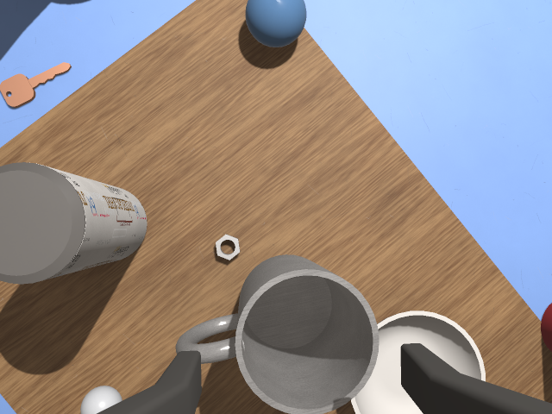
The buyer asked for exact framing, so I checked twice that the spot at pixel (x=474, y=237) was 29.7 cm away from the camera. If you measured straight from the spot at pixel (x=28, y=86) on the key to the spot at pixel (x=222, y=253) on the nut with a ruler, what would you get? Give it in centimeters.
15.6 cm
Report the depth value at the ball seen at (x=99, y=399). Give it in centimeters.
25.8 cm
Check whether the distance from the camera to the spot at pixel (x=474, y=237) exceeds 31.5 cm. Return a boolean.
False
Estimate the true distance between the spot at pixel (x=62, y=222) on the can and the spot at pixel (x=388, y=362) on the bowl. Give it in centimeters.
21 cm
